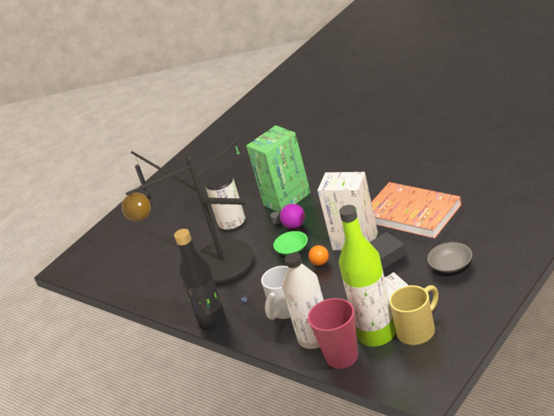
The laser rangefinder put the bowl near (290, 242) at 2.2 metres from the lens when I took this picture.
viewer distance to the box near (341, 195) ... 2.1 metres
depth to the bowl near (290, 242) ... 2.2 metres
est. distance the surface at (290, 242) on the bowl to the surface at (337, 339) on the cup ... 0.4 metres
